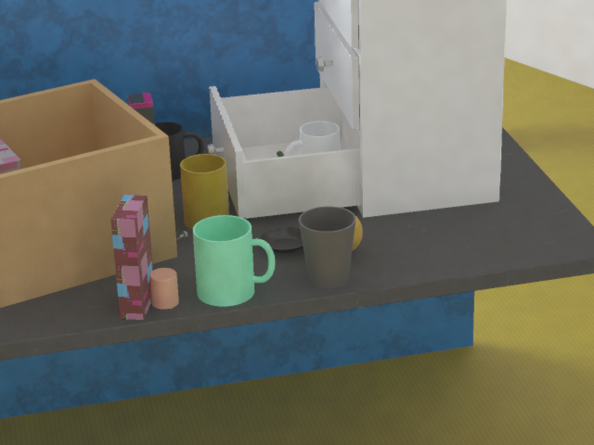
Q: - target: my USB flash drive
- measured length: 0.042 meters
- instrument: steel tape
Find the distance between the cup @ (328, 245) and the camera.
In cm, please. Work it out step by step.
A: Actual size: about 13.1 cm
Edges: (327, 207), (327, 287)
Apparent size = 287 - 207 = 80 px
Focal length: about 1500 px
Depth = focal length * actual size / apparent size = 1500 * 13.1 / 80 = 245.6 cm
